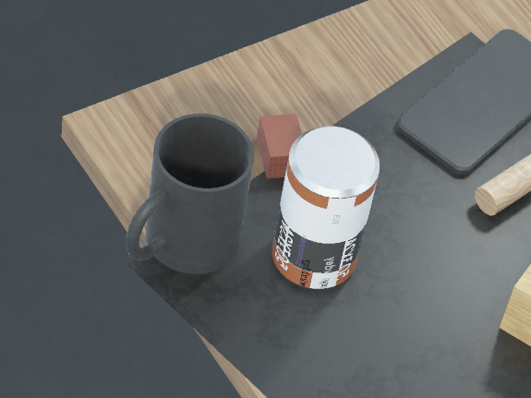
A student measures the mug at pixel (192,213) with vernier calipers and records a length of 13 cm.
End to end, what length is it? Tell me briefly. 13 cm.
